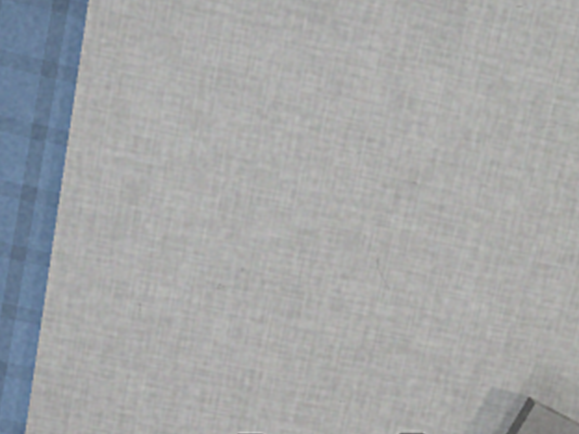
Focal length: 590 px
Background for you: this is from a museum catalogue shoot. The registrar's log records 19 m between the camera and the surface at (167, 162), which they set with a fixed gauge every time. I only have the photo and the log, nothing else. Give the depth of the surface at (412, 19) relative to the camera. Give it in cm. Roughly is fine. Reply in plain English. 18 centimeters or so.
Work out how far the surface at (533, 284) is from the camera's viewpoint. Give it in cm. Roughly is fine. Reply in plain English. It's roughly 18 centimeters from the lens.
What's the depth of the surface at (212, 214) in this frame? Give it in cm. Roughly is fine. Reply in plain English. The depth is 19 centimeters.
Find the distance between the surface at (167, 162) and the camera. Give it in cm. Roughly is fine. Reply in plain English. About 19 centimeters, going by the photo. Is 19 m a typo?
